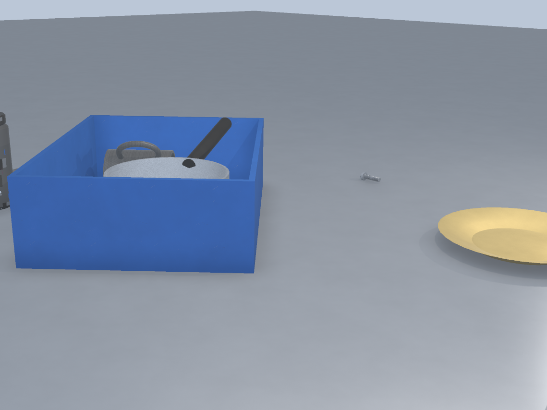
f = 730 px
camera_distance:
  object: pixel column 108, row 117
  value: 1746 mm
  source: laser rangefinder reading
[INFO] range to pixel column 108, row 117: 1746 mm
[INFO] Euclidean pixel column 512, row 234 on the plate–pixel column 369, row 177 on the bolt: 458 mm
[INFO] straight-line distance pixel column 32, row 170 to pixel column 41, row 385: 519 mm
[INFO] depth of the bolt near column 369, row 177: 1839 mm
